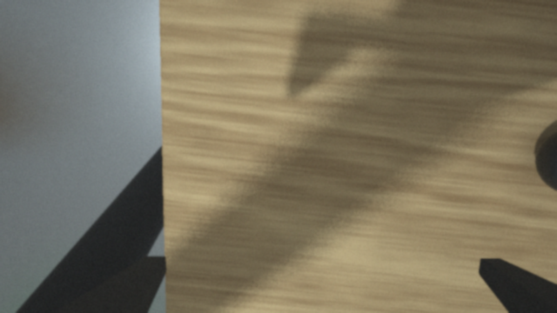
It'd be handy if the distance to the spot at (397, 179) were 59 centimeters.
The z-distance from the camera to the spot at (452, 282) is 28 centimeters.
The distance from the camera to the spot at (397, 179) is 24 centimeters.
